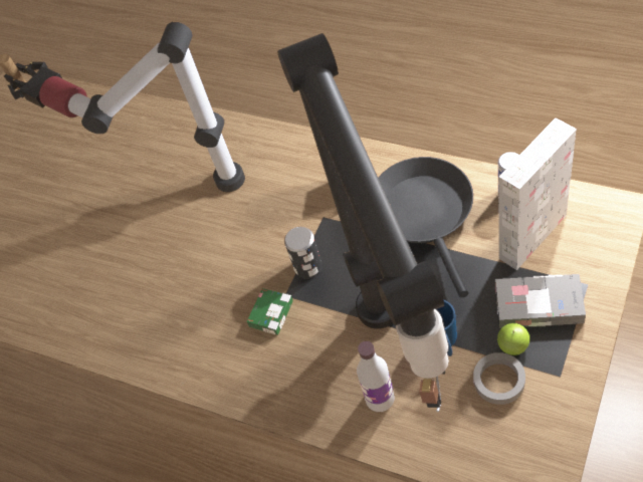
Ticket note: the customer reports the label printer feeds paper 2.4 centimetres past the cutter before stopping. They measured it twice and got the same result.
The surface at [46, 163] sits 234 centimetres from the camera.
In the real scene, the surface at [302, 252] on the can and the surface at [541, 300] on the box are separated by 51 centimetres, point to point.
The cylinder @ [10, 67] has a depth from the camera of 197 centimetres.
